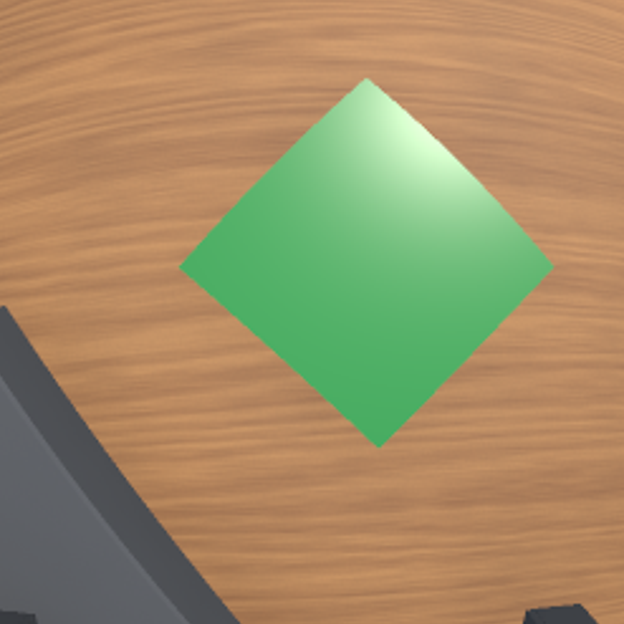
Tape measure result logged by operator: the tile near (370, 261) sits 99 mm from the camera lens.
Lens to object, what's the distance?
99 mm
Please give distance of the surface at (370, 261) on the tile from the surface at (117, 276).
49 mm
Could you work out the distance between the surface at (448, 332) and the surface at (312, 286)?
27 mm
